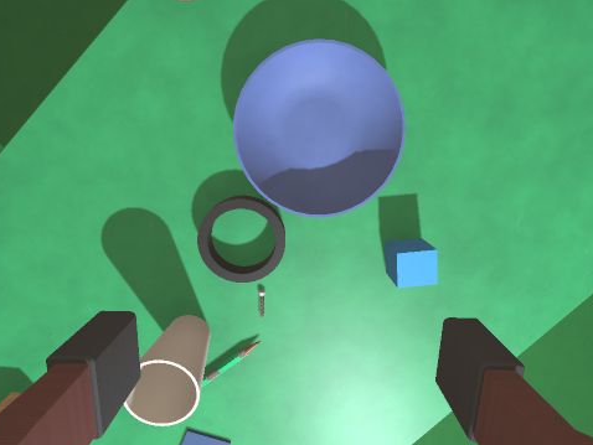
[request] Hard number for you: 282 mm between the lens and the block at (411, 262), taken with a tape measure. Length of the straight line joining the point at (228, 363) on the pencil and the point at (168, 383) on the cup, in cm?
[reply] The segment joining the point at (228, 363) on the pencil and the point at (168, 383) on the cup has a length of 5.7 cm.
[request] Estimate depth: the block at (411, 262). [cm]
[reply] The range from the camera to the block at (411, 262) is 28.2 cm.
